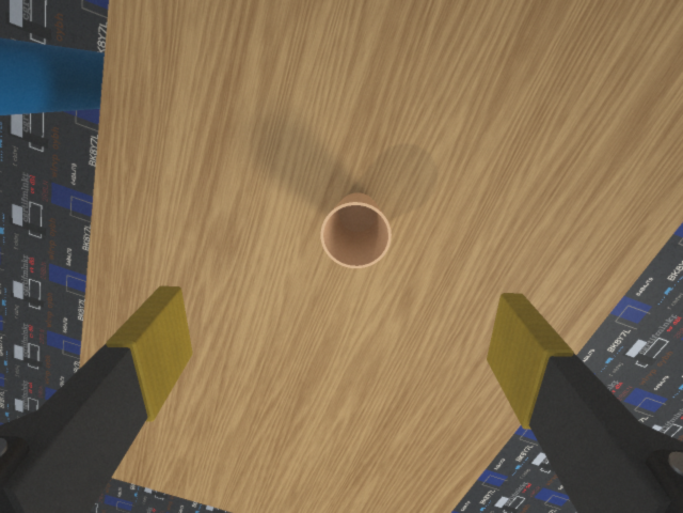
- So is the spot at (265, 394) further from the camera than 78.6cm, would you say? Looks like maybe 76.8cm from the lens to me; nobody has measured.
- No
